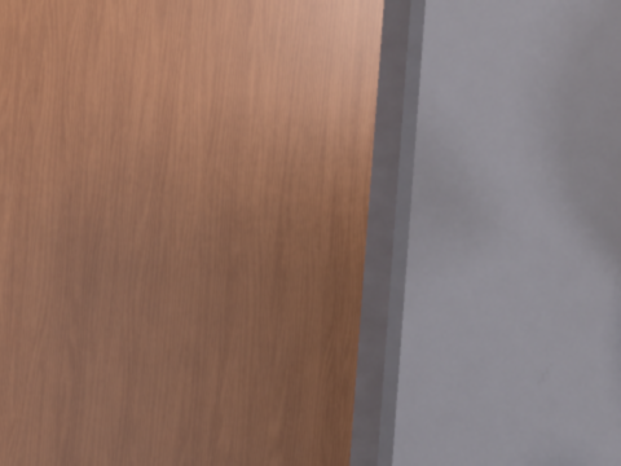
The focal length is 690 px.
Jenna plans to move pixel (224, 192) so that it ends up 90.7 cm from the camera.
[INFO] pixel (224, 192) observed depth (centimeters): 70.5
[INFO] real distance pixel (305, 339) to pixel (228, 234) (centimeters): 13.5
